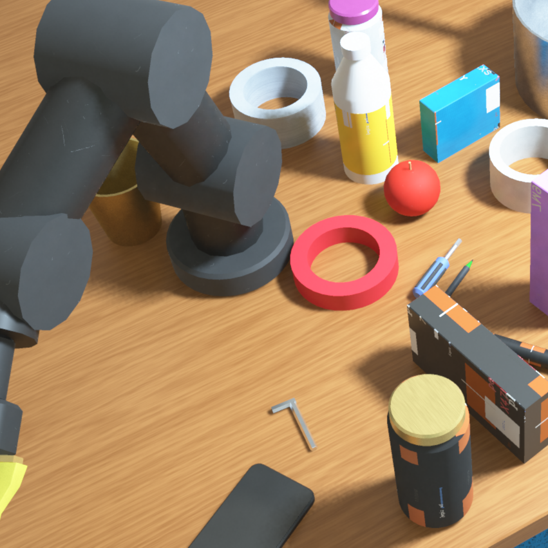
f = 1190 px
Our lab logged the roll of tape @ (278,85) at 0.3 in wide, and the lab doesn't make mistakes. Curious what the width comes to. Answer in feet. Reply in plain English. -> Roughly 0.3 ft. The 0.3 in figure must have the wrong number or unit.
